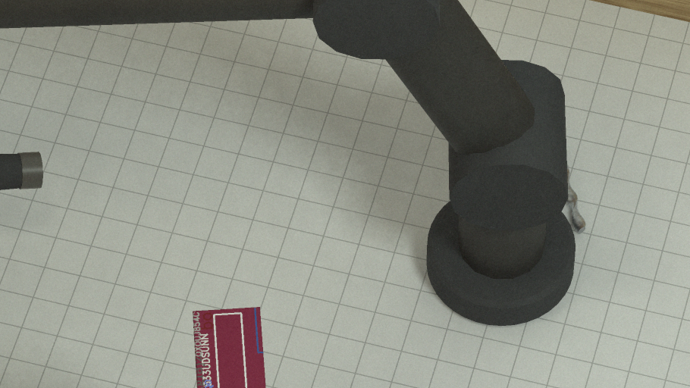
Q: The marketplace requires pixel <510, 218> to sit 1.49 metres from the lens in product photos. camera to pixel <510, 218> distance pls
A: roughly 3.13 metres
